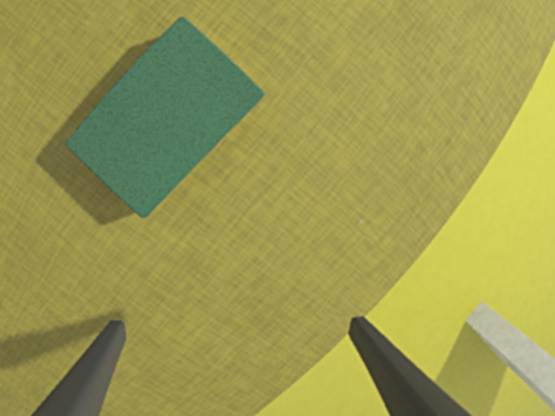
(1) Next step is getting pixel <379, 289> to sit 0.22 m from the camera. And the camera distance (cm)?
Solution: 26.9
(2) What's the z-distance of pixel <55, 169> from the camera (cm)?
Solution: 20.6
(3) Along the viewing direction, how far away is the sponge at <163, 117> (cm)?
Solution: 18.6
